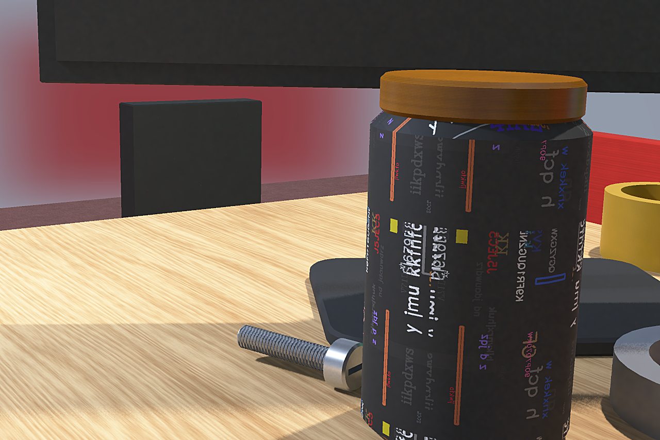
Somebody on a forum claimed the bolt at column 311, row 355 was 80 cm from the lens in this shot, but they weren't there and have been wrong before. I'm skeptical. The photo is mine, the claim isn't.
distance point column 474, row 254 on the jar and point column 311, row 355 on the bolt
12.9 cm
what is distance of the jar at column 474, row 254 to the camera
35 cm
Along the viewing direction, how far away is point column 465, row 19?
53.5 cm
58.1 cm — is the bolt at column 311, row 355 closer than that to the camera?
Yes
